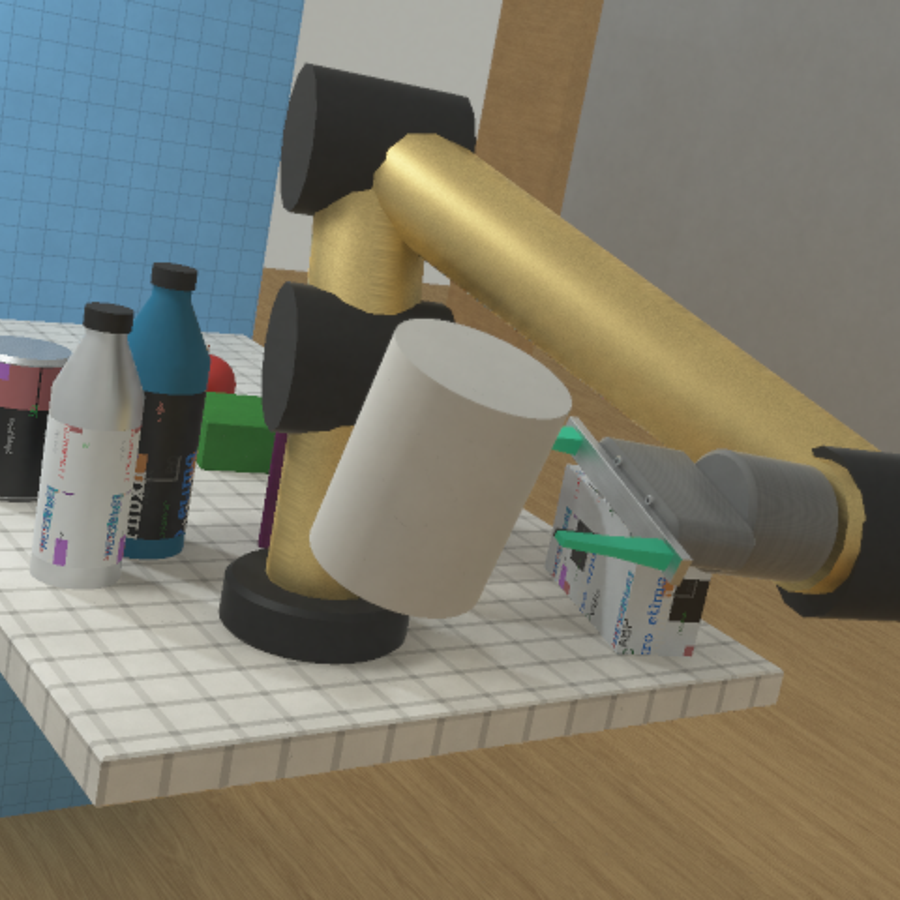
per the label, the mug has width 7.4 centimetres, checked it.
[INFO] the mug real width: 7.4 centimetres.
